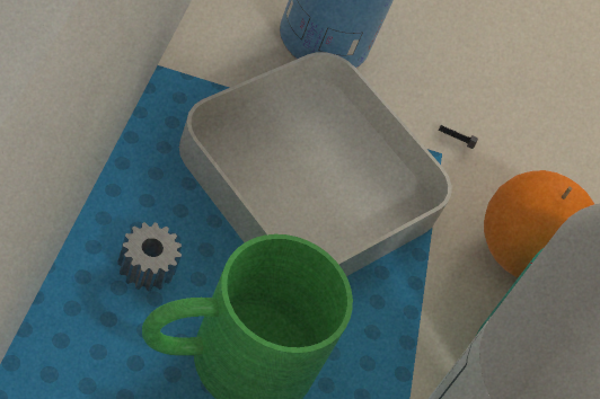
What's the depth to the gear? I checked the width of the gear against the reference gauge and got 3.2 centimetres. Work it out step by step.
Physical span ≈ 3.2 cm, as given
Opposite edges: (122, 248), (176, 266)
Span in pixels = √((176 − 122)² + (266 − 248)²) = 57 px
Focal length ≈ 1260 px
Distance from the camera = focal length × physical span / span in pixels = 1260 × 3.2 / 57 = 70.7 cm
